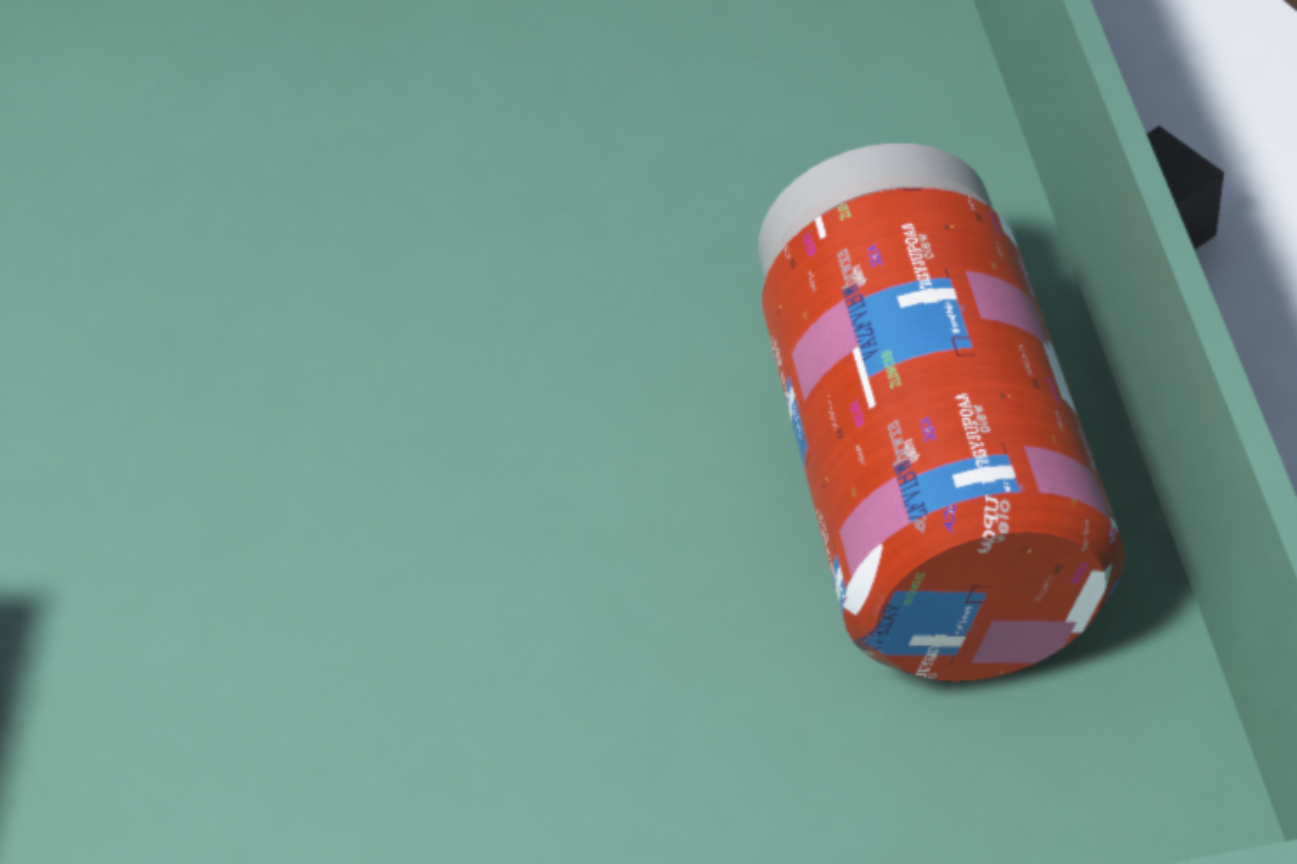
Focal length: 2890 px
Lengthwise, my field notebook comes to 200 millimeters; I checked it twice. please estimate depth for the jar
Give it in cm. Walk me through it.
Real size ≈ 12.8 cm
Edge pixels: (833, 158), (1014, 671)
Size in pixels = sqrt((1014 - 833)^2 + (671 - 158)^2) = 544 px
Depth = focal length * real size / size in pixels = 2890 * 12.8 / 544 = 68.0 cm
